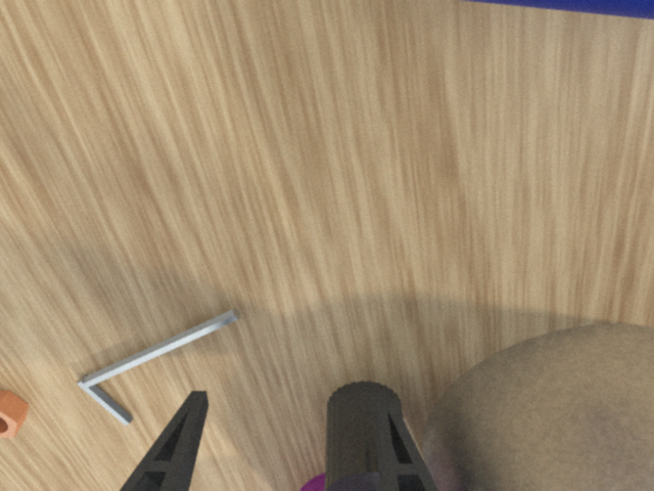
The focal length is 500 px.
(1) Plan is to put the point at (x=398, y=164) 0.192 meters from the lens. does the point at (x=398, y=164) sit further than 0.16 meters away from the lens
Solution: No
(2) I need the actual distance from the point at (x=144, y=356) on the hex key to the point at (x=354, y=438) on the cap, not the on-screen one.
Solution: 0.059 meters
